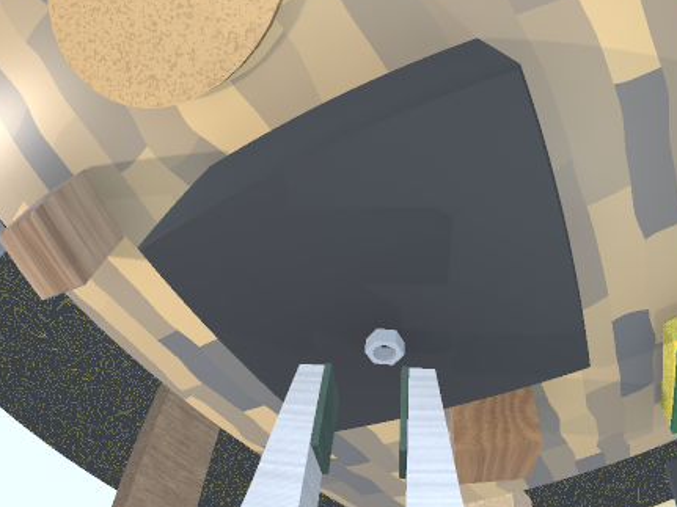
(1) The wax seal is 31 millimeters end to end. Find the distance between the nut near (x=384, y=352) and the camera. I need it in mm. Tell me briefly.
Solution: 116 millimeters from the camera.
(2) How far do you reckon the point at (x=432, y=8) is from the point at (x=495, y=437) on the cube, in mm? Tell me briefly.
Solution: approx 184 millimeters
